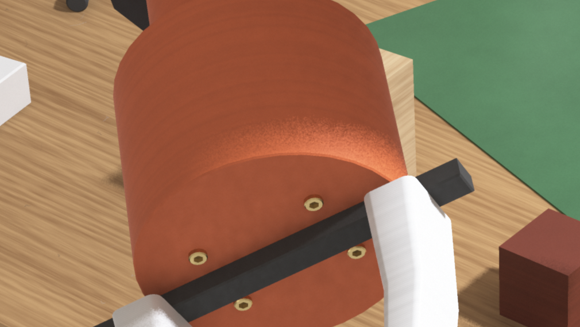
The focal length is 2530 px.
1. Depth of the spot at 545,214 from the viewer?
approx. 100.3 cm
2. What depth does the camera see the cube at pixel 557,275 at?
approx. 97.1 cm
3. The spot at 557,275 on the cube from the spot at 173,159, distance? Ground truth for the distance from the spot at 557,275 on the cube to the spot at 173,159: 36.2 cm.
36.2 cm
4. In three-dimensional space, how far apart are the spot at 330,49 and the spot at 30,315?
approx. 39.2 cm
